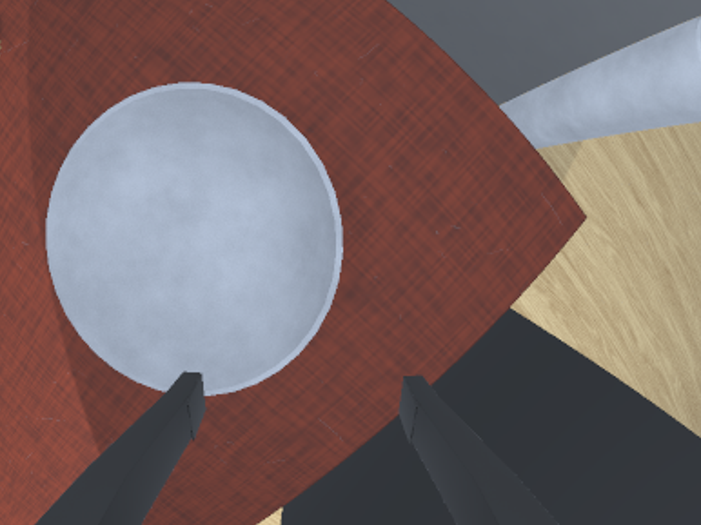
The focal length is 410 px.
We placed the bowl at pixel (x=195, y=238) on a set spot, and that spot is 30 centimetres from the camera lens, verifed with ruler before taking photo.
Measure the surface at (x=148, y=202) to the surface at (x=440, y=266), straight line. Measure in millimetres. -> I get 236mm.
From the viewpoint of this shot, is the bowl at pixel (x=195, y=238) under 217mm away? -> No.
